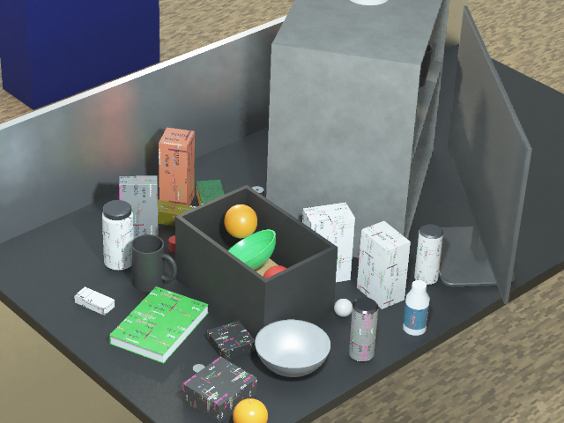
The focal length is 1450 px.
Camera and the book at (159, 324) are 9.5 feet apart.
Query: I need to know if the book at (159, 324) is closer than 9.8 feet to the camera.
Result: yes
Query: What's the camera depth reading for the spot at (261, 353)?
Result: about 9.3 feet
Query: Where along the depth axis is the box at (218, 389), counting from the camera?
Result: about 8.9 feet
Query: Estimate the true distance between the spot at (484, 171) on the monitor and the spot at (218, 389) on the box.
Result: about 2.4 feet
